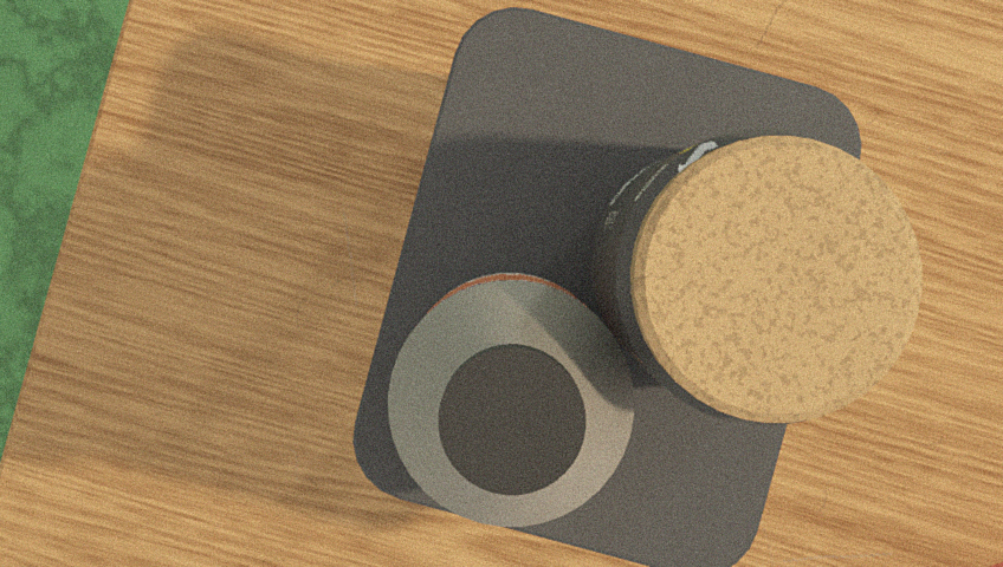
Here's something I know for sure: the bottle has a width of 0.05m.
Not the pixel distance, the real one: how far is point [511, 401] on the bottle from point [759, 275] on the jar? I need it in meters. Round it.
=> 0.05m
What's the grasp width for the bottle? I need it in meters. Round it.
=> 0.05m
